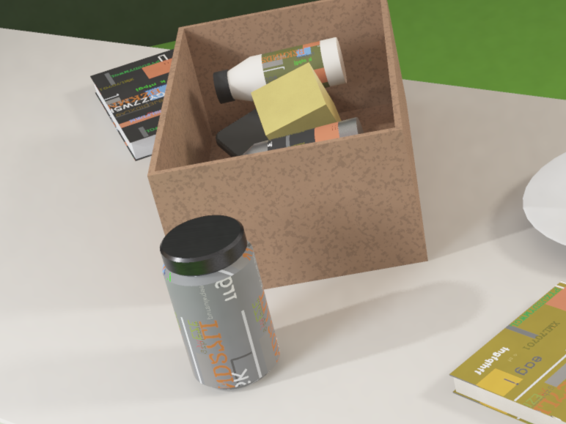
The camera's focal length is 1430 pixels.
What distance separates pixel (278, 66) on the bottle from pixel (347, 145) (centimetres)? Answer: about 22.3 cm
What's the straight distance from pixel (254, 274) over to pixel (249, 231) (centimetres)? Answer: about 11.6 cm
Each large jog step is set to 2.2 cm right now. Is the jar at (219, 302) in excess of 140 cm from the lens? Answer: no
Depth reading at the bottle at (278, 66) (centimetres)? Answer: about 129.3 cm
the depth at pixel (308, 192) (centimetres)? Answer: about 111.3 cm
